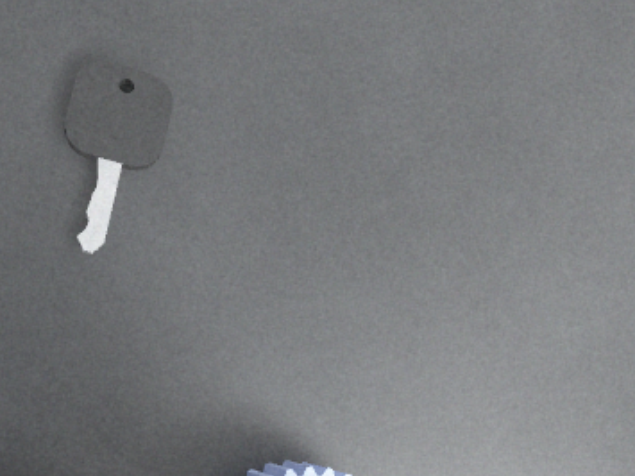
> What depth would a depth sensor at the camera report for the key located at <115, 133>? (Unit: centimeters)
About 18.4 centimeters
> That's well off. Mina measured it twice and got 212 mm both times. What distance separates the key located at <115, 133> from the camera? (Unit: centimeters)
21.2 centimeters
